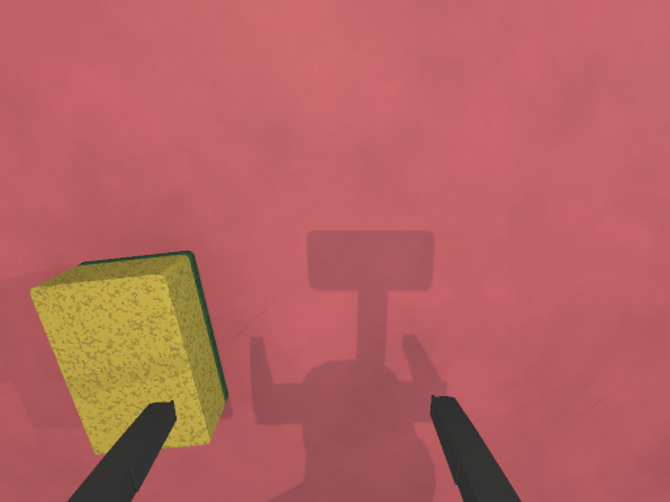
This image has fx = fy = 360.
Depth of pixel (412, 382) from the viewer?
roughly 219 mm
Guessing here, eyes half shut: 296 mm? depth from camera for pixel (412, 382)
roughly 219 mm
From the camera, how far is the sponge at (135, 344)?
roughly 169 mm
